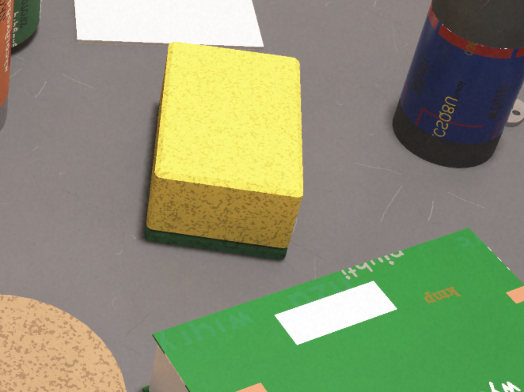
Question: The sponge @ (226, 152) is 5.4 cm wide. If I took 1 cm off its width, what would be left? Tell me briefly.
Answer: Going by the figure you gave, it's 4.4 cm.

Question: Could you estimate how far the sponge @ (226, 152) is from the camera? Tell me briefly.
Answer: 44.3 cm from the camera.

